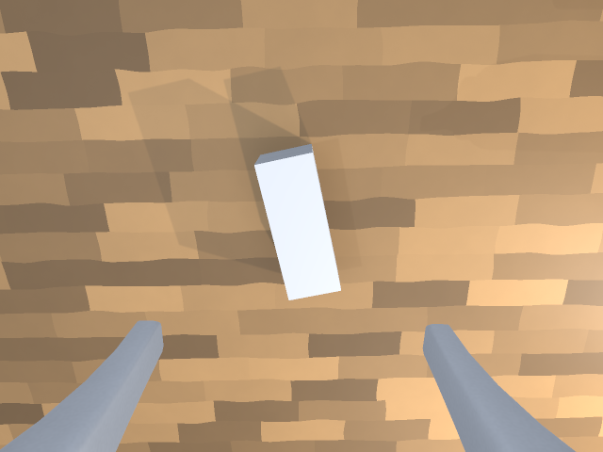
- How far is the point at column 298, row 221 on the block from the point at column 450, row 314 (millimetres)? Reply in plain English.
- As the crow flies, the point at column 298, row 221 on the block to the point at column 450, row 314 is 203 mm.
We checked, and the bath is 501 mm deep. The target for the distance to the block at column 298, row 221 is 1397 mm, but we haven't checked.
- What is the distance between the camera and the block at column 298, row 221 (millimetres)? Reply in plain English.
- The depth of the block at column 298, row 221 is 345 mm.
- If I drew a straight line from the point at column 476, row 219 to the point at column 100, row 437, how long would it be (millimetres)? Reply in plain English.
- The 3D distance between the point at column 476, row 219 and the point at column 100, row 437 comes to 380 mm.
